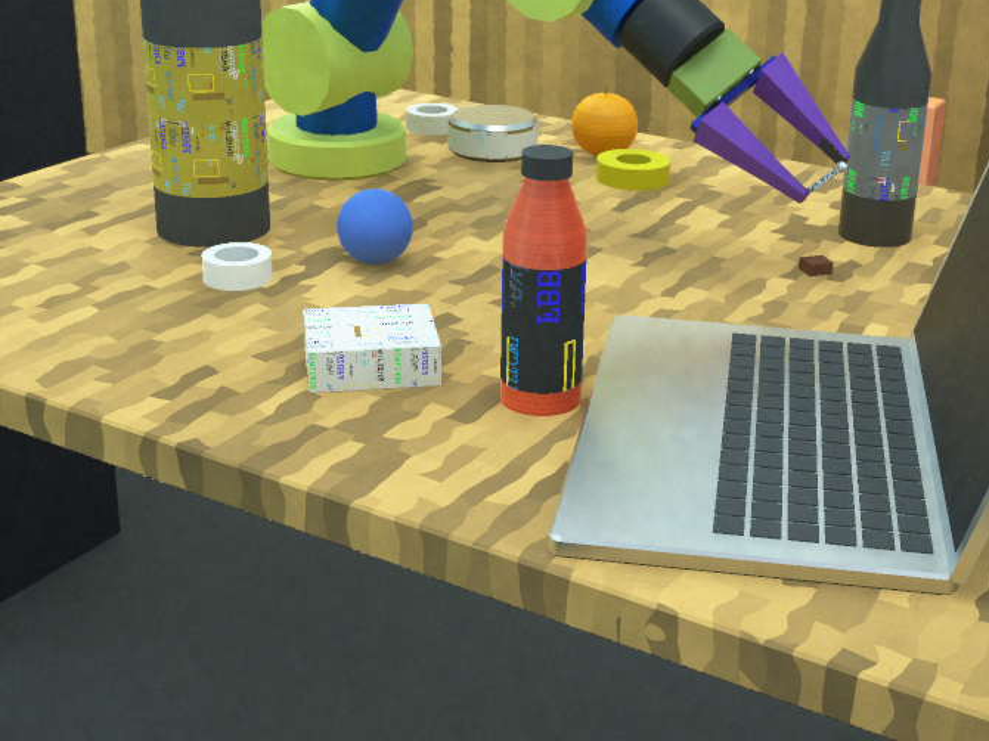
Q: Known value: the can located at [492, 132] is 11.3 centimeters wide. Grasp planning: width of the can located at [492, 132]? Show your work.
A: Physical span = 11.3 cm (given)
There's nothing to calculate: the width is 11.3 cm.
